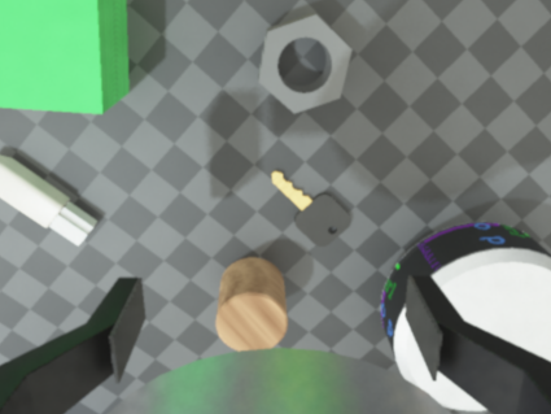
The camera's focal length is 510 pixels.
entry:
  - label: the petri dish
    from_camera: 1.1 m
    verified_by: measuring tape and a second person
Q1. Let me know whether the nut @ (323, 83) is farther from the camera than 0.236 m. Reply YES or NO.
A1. NO

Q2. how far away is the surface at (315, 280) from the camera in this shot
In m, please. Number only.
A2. 0.248

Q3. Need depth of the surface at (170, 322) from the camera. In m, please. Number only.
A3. 0.254

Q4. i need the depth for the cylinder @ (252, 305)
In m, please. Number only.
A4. 0.214

